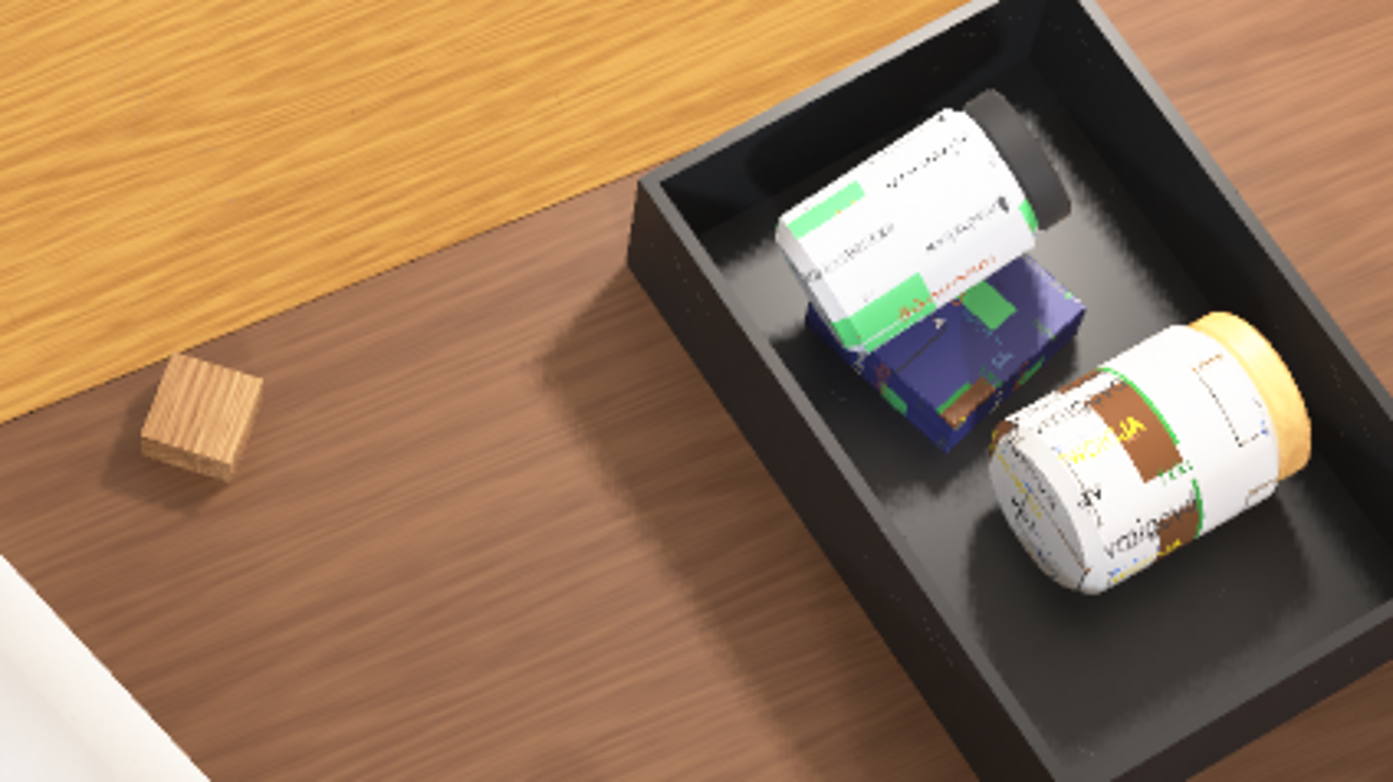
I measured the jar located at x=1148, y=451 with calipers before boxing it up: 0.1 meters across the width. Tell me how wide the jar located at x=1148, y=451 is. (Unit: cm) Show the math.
Physical size ≈ 10.0 cm (given)
So the width is 10.0 cm.
